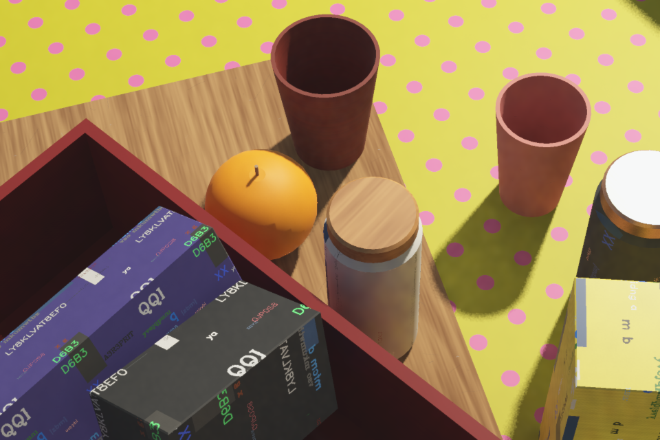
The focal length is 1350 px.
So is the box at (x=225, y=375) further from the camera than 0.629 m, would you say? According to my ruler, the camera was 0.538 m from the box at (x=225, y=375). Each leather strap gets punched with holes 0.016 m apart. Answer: nope
